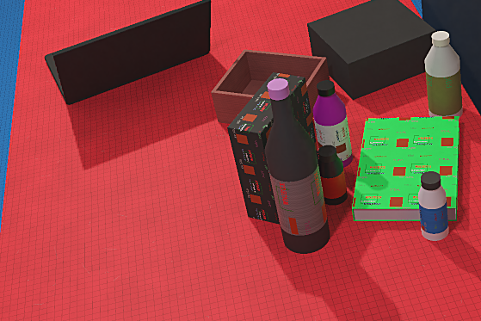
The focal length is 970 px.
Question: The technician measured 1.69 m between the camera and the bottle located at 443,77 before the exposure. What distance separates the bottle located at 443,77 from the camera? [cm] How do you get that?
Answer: Distance = 169.0 cm (given)
So the depth is 169.0 cm.
